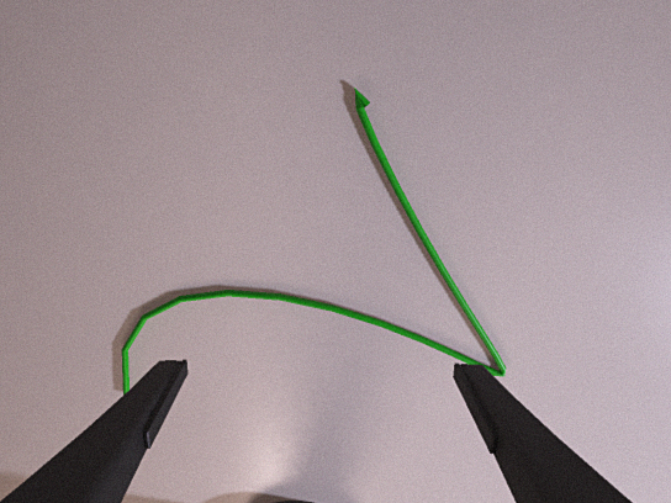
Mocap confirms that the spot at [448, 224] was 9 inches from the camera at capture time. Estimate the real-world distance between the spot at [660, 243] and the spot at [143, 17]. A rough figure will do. 11 inches
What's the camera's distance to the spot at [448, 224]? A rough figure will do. 9 inches
